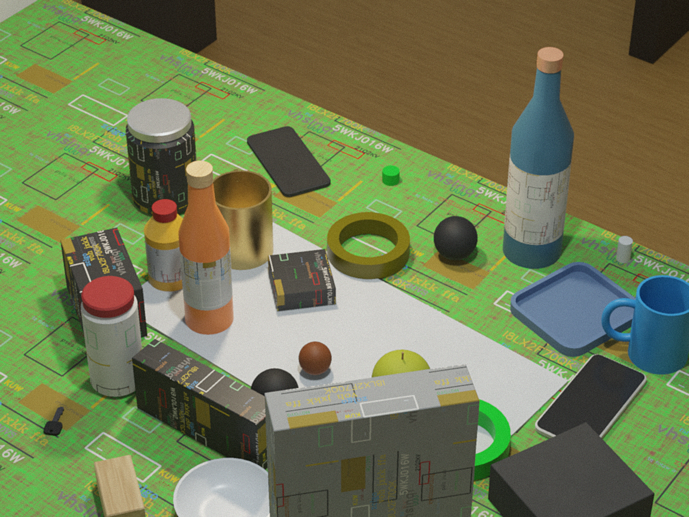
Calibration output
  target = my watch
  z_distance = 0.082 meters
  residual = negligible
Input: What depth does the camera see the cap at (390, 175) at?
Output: around 2.28 meters
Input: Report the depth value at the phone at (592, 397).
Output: around 1.97 meters
